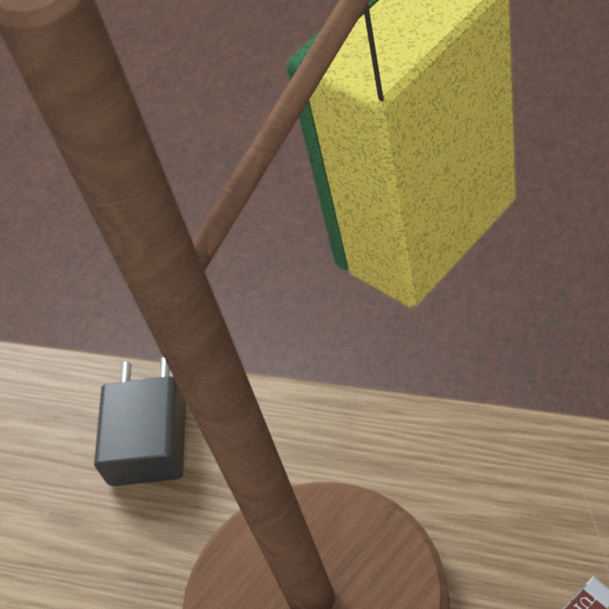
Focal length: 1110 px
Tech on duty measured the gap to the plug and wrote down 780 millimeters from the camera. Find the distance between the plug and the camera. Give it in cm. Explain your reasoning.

Depth ≈ 78.0 cm (your figure)
No estimate is needed, so the answer is 78.0 cm.
